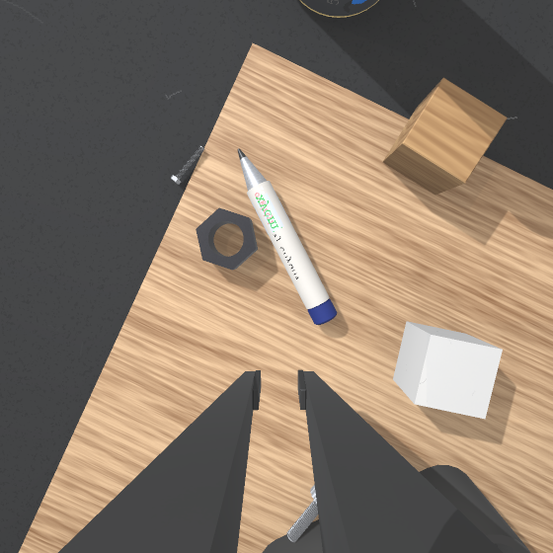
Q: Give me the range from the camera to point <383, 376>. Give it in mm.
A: approx. 185 millimetres
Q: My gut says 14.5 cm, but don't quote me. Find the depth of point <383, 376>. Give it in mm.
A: approx. 185 millimetres
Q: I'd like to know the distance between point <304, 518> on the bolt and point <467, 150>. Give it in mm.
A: approx. 187 millimetres
